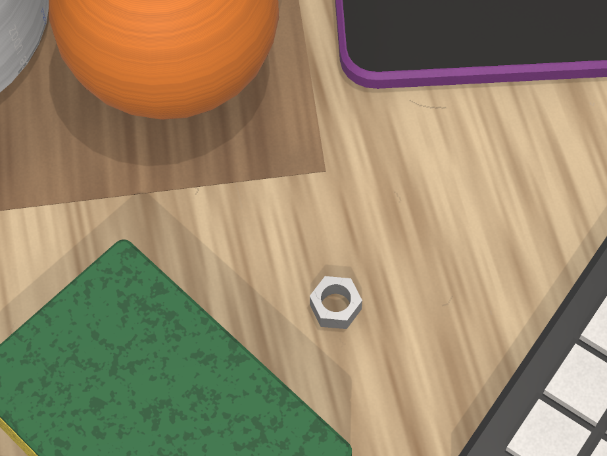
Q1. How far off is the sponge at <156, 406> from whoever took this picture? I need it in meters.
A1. 0.355

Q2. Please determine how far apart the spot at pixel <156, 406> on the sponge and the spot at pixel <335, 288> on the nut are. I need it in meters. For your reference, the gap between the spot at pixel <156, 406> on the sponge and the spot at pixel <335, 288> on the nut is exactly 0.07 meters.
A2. 0.07

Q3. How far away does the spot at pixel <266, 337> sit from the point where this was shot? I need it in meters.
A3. 0.401

